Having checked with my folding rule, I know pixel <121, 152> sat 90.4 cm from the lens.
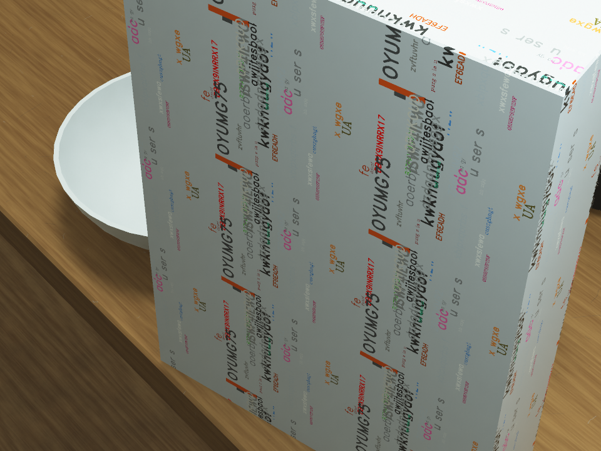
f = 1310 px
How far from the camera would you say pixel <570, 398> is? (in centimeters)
The distance between the lens and pixel <570, 398> is 78 cm.

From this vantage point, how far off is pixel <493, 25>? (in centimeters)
In camera coordinates, pixel <493, 25> has a depth of 51.5 cm.

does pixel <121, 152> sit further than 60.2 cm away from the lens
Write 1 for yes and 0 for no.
1

